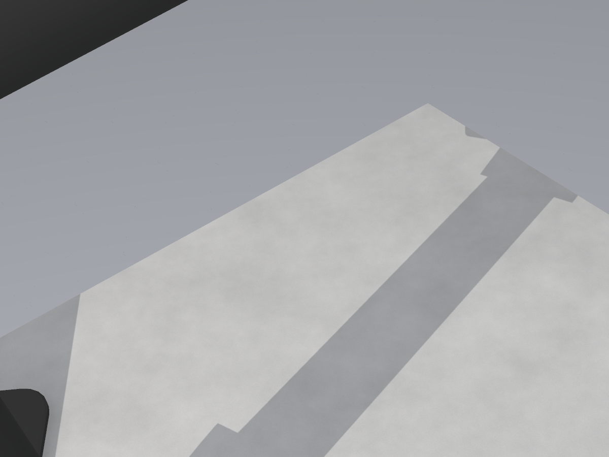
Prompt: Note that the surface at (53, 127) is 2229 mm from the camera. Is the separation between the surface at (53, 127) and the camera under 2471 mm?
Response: yes

